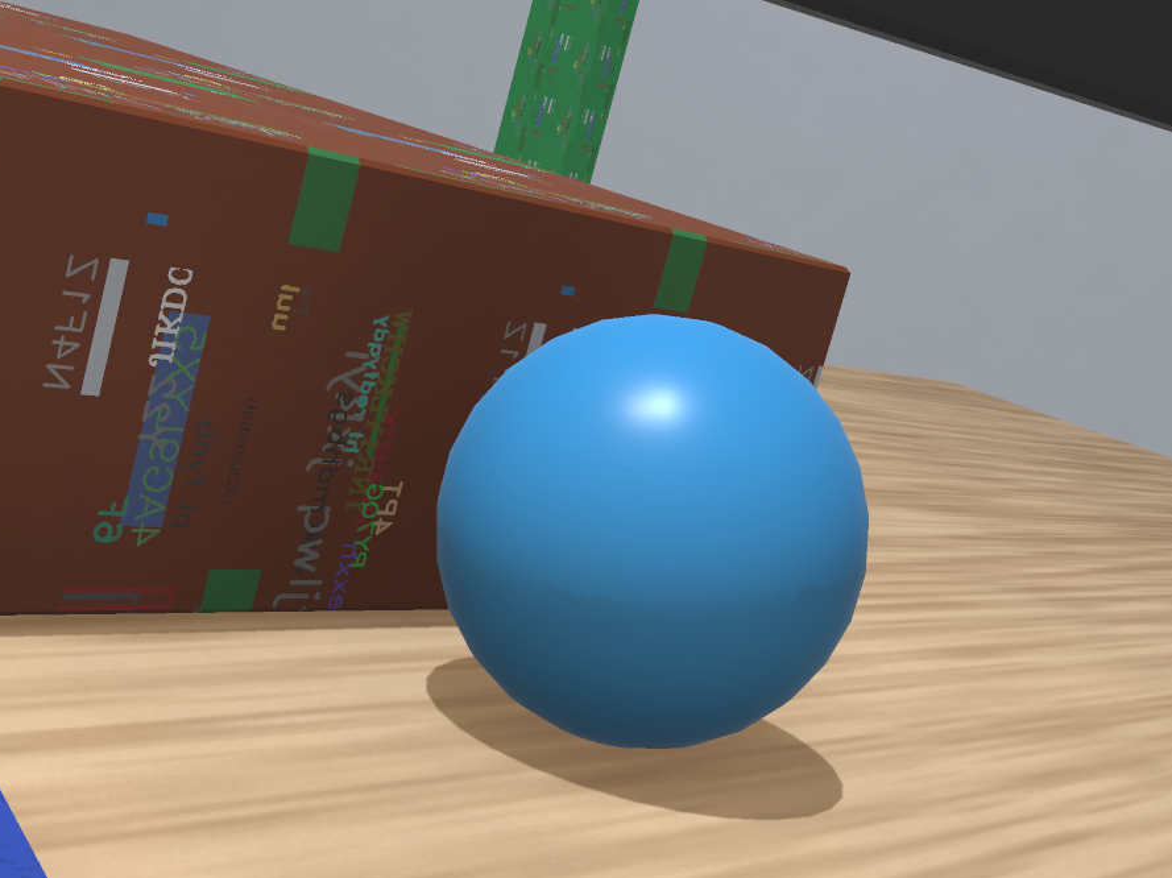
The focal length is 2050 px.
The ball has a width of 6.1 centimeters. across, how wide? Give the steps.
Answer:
Real span ≈ 6.1 cm (from the question)
No estimate is needed, so the answer is 6.1 cm.
